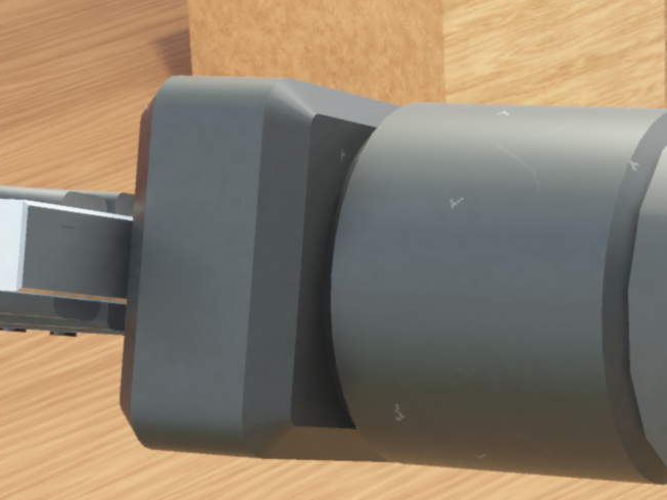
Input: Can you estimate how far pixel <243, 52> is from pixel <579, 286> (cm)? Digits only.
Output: 311.2
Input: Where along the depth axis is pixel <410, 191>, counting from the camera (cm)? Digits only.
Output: 42.3
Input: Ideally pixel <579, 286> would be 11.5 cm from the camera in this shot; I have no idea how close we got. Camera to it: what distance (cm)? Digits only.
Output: 40.8
